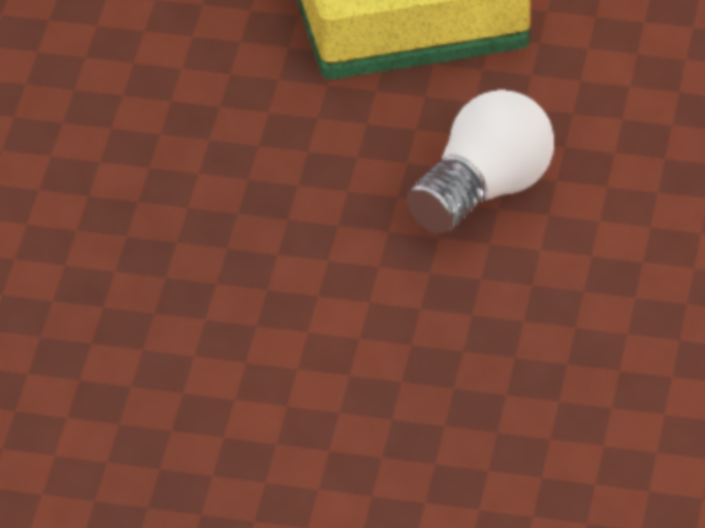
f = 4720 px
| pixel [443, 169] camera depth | 1.35 m |
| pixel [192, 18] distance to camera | 1.43 m |
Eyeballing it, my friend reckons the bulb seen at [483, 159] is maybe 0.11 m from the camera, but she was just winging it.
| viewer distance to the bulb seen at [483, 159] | 1.35 m |
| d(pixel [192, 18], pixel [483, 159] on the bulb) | 0.13 m |
